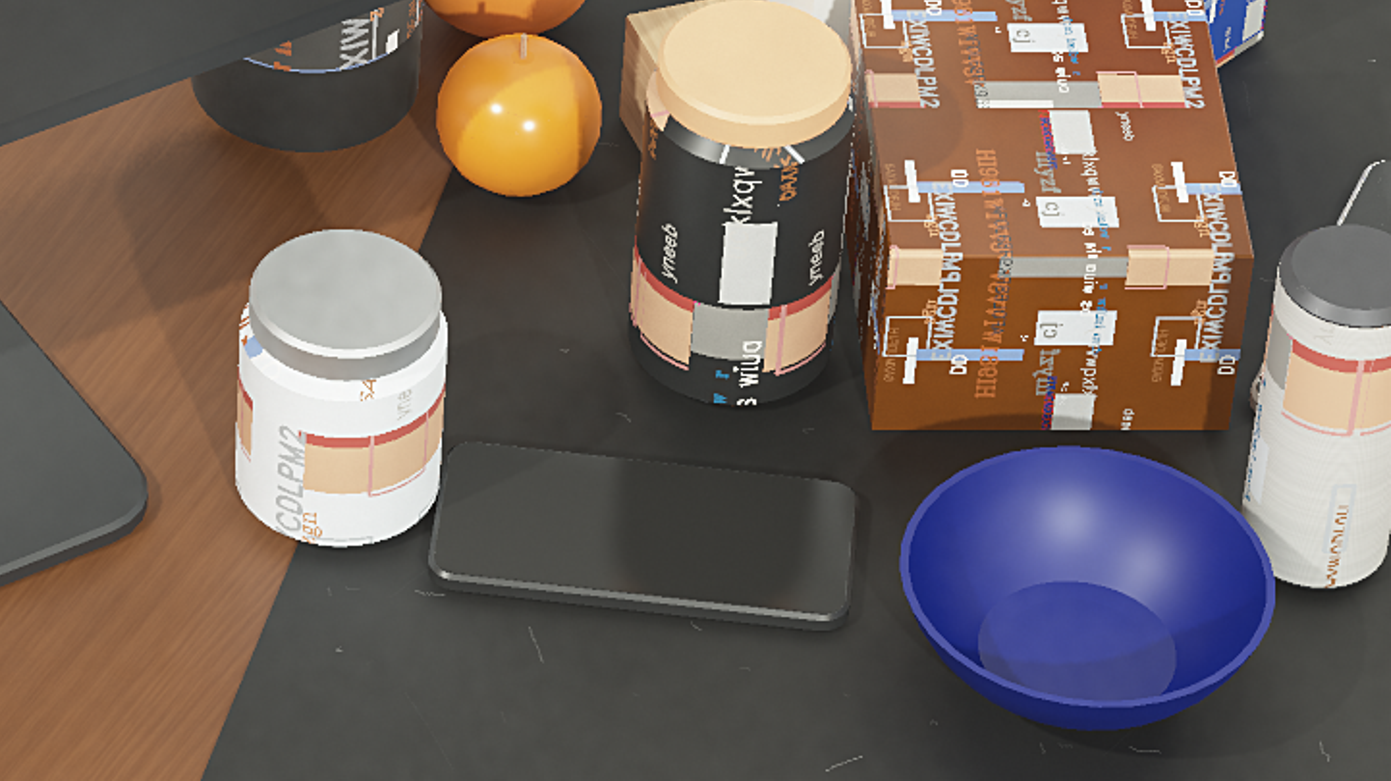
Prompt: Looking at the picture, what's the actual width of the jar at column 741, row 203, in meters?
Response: about 0.07m

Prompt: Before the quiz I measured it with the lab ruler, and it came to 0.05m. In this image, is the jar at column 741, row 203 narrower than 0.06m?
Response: yes

